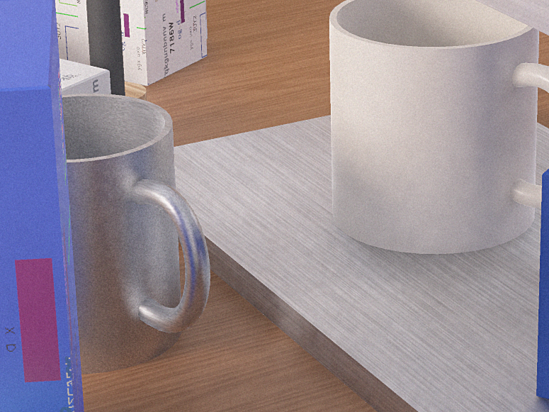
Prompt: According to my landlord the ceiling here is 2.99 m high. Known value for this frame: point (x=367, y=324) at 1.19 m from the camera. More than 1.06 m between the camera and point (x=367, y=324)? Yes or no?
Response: Yes

